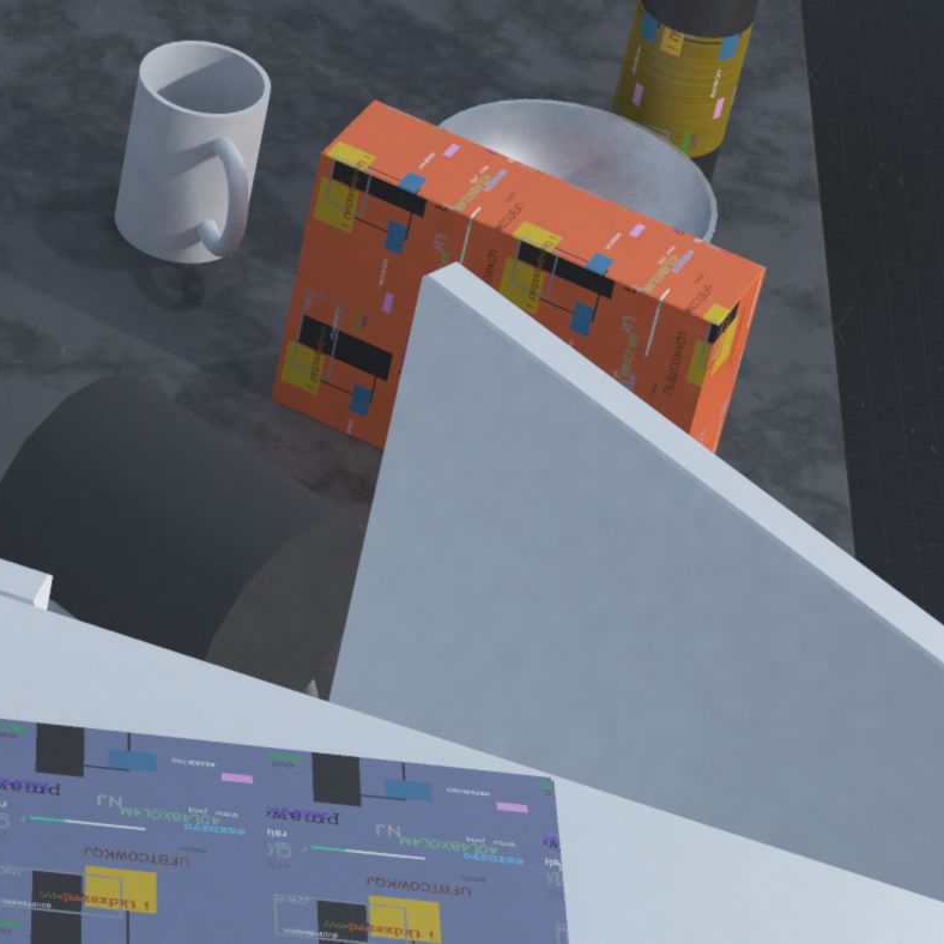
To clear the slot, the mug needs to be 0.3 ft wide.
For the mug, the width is 0.2 ft.
